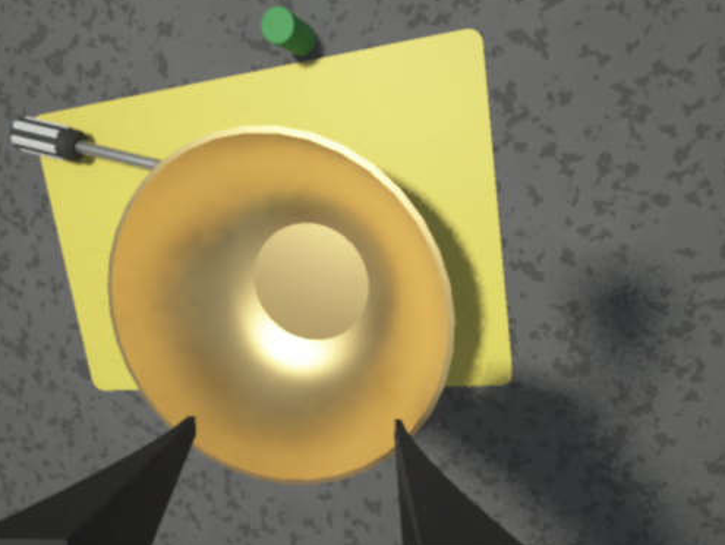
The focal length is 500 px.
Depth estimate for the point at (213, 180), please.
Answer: Around 288 mm
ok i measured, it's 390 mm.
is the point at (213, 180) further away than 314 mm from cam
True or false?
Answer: True
